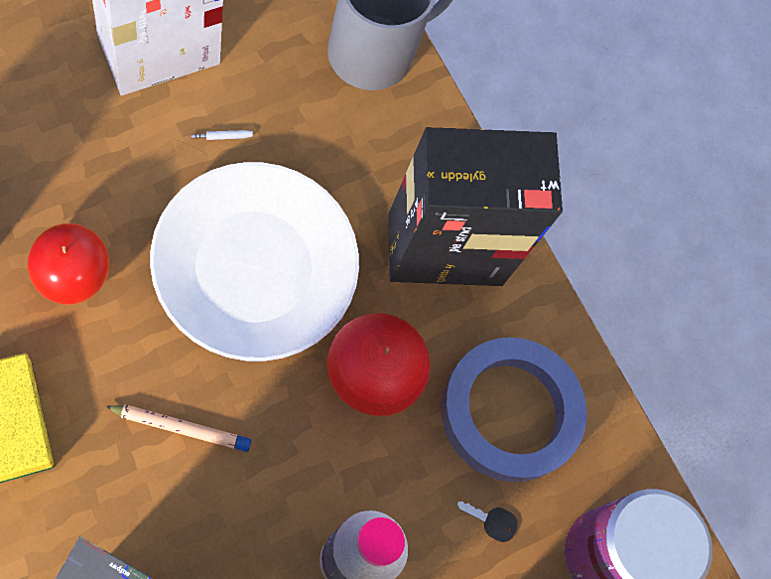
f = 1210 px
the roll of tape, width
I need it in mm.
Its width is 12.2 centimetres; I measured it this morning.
122 mm
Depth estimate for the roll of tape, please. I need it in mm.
approx. 1064 mm
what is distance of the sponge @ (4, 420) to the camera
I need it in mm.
approx. 1029 mm
